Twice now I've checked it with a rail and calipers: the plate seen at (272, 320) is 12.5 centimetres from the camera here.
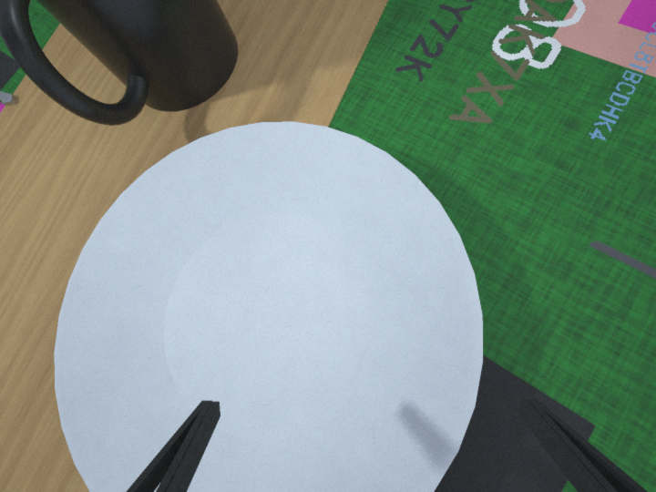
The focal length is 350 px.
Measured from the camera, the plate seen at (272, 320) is 12.5 centimetres away.
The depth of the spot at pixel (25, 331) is 14.5 centimetres.
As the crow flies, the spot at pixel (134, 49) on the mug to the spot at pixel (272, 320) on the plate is 10.9 centimetres.
